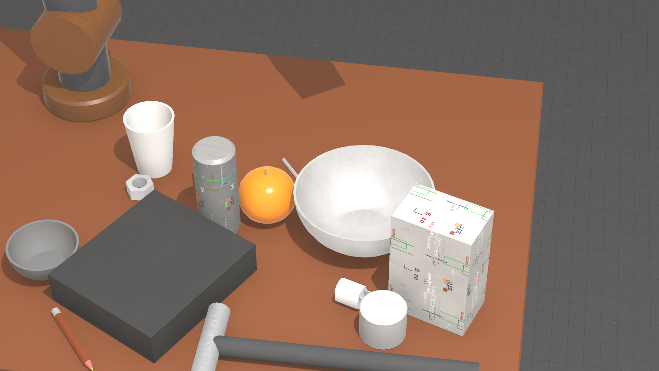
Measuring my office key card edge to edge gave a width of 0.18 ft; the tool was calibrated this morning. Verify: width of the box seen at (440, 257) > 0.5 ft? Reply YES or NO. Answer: NO.
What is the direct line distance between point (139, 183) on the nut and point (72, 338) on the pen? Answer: They're about 0.9 ft apart.
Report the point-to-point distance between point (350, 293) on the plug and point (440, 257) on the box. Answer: Straight line: 0.5 ft.
